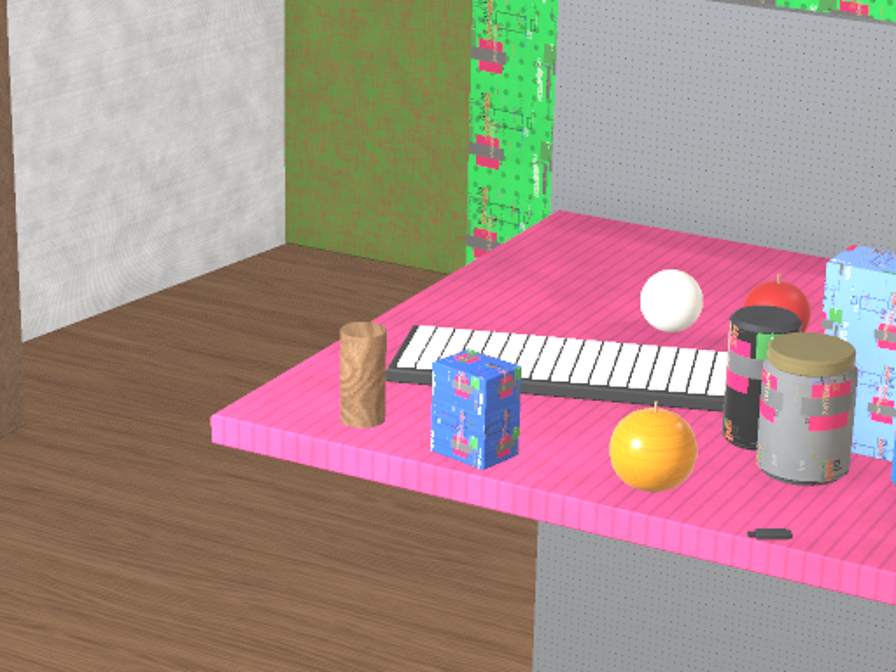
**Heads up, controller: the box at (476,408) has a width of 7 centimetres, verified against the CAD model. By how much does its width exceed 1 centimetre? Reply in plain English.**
That comes to 6 centimetres.

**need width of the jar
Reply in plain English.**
The width across the jar works out to 7 centimetres.

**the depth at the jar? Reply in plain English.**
The range from the camera to the jar is 197 centimetres.

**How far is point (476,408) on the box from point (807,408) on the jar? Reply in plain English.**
Going straight from point (476,408) on the box to point (807,408) on the jar covers 26 centimetres.

